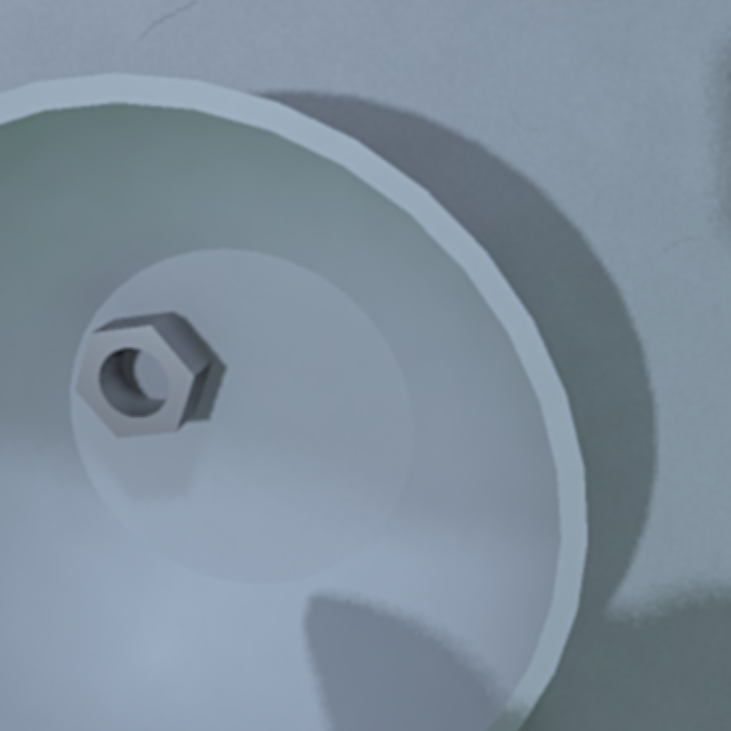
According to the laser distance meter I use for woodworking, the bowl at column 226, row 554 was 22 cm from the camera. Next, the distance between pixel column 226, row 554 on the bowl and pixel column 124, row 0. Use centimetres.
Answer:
11.1 centimetres
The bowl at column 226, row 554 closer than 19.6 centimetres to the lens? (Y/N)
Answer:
N
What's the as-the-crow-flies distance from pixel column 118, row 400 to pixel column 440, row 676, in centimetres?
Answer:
8.2 centimetres
